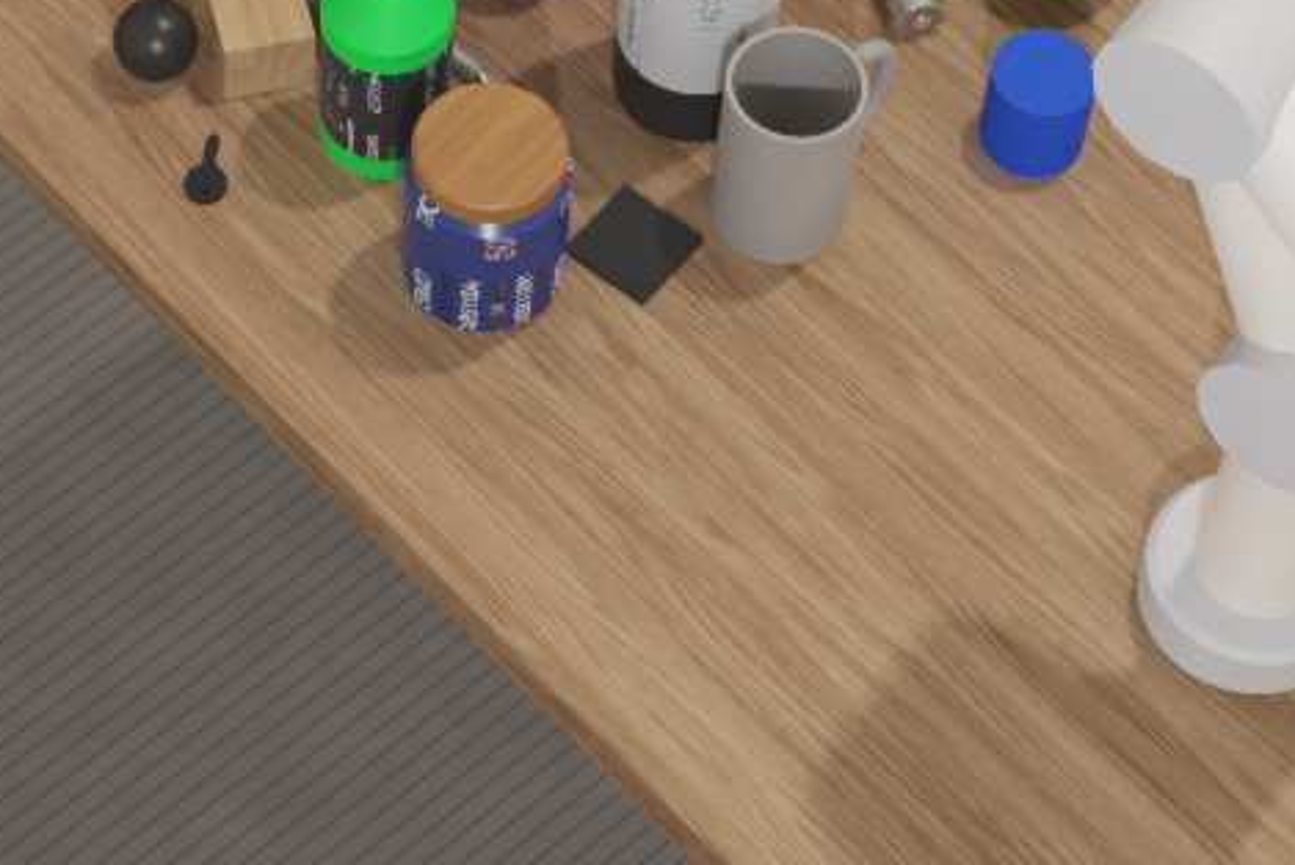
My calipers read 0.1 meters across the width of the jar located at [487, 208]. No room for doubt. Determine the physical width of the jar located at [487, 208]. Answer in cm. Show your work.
Physical span ≈ 10.0 cm (your figure)
No estimate is needed, so the answer is 10.0 cm.
